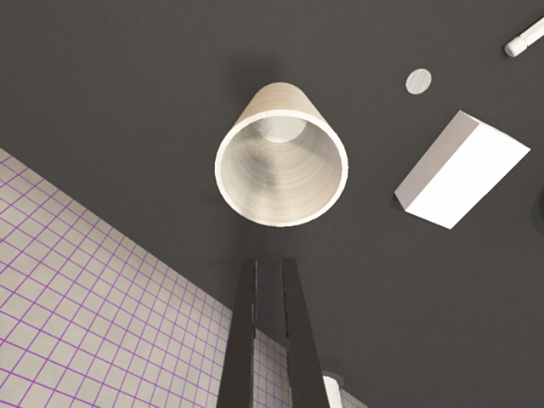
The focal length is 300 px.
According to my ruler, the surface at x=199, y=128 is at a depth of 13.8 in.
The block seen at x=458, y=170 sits 12.9 in from the camera.
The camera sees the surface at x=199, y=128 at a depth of 13.8 in.
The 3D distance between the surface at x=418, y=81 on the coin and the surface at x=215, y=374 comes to 21.6 in.
